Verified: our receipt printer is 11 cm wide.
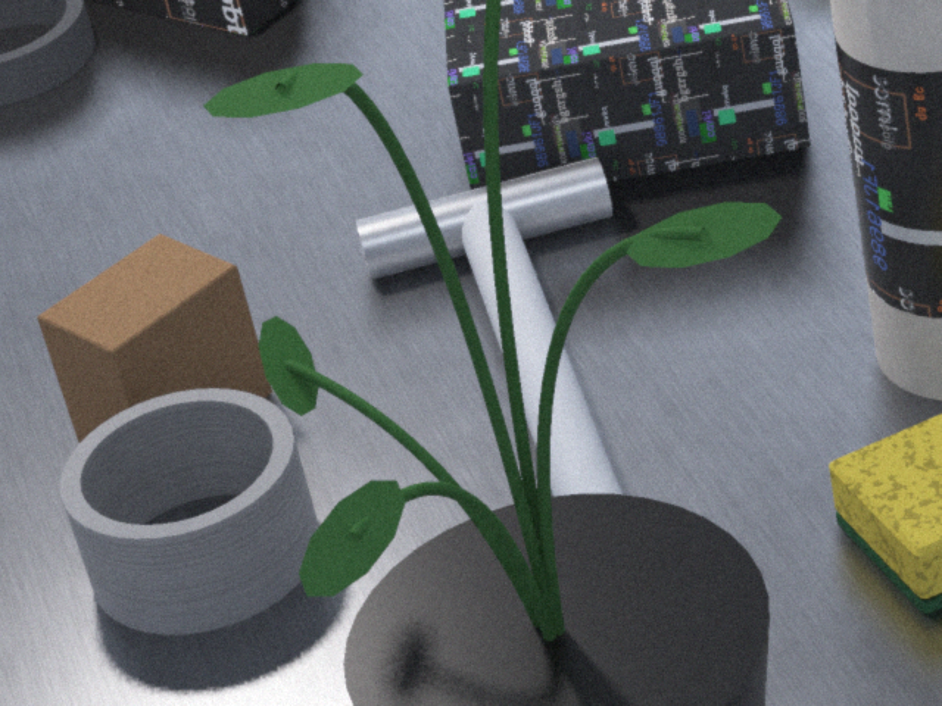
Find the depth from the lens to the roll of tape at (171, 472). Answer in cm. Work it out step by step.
Real span ~ 8.9 cm
Edge pixels: (80, 549), (303, 474)
Apparent span = sqrt((303 - 80)**2 + (549 - 474)**2) = 235 px
Focal length ~ 2900 px
Depth = focal length * real span / apparent span = 2900 * 8.9 / 235 = 109.8 cm
